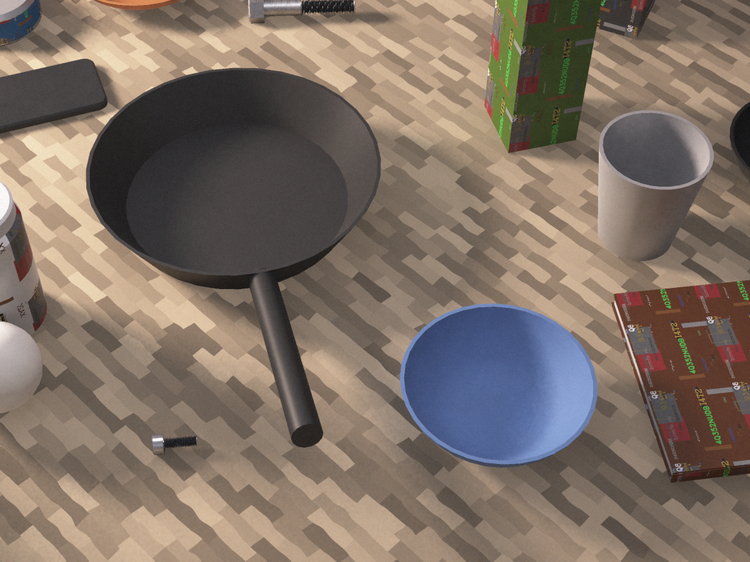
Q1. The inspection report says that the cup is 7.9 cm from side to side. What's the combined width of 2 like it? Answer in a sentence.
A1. That would be 15.8 cm.

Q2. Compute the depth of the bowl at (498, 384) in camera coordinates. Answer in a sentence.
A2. The z-distance from the camera to the bowl at (498, 384) is 96.4 cm.

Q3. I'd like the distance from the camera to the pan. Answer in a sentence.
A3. The pan is at a depth of 108.8 cm.

